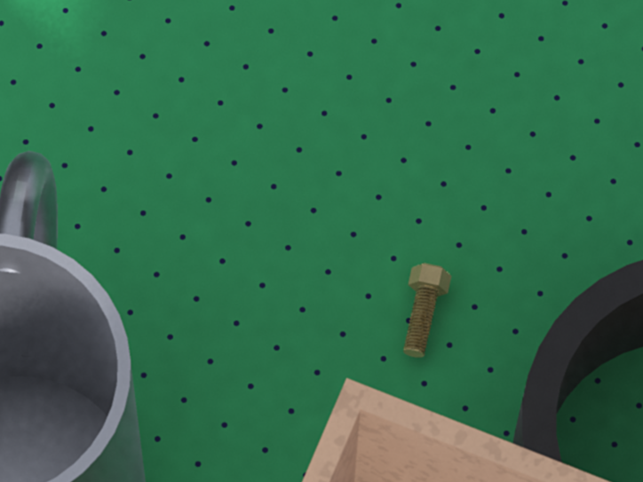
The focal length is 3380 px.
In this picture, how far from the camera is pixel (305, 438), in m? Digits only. 0.894
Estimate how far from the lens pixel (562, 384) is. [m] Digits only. 0.865
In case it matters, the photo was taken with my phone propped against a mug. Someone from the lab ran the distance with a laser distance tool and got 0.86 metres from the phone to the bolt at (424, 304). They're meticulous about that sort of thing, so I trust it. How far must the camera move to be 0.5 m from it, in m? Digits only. 0.36
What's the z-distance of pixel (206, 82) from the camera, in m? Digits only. 0.888
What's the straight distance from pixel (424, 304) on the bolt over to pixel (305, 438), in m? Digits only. 0.045
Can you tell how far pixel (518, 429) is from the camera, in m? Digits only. 0.823
